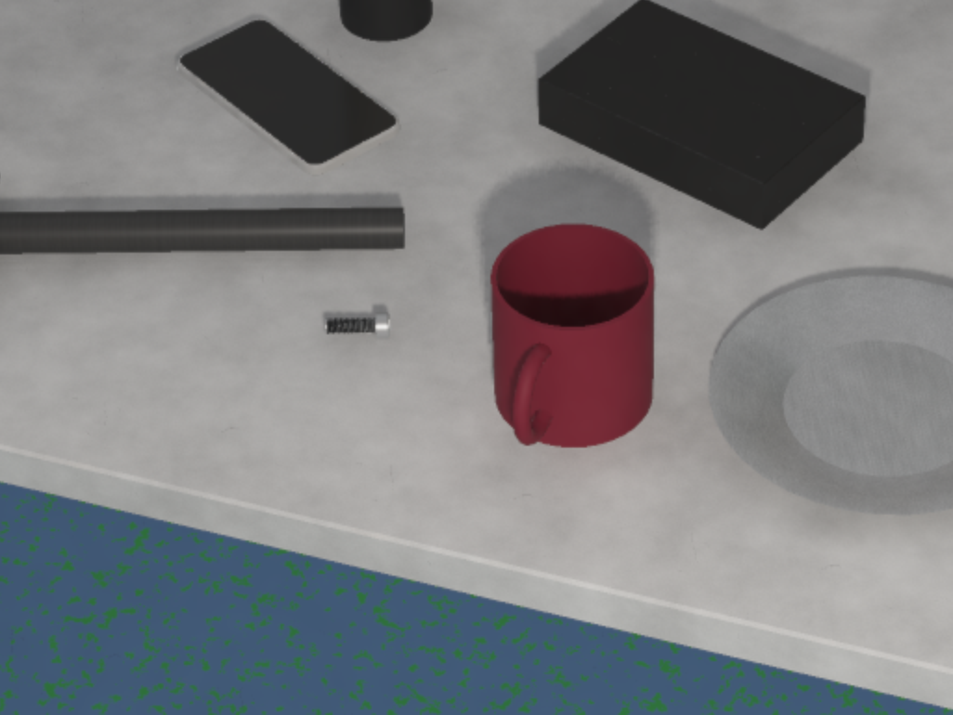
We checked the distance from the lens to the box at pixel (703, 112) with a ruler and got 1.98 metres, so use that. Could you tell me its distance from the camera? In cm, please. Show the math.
Depth = 198.0 cm (your figure)
No estimate is needed, so the answer is 198.0 cm.
